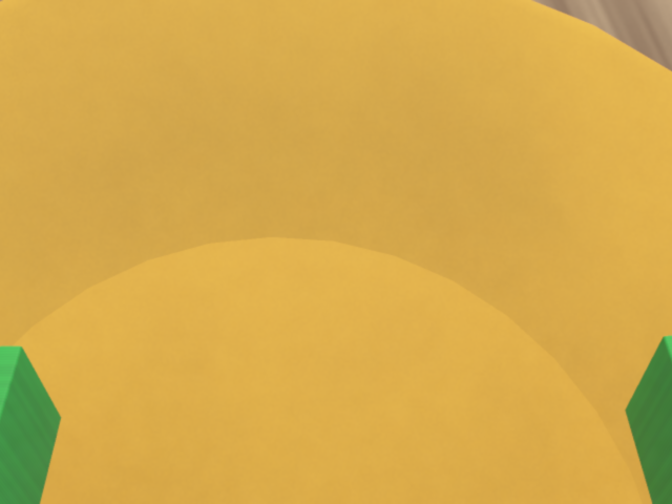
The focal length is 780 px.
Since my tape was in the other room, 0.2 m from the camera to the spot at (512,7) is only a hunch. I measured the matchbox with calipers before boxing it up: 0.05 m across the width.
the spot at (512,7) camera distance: 0.16 m
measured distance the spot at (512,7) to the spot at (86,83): 0.088 m
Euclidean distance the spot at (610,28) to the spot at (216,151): 0.098 m
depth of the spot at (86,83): 0.158 m
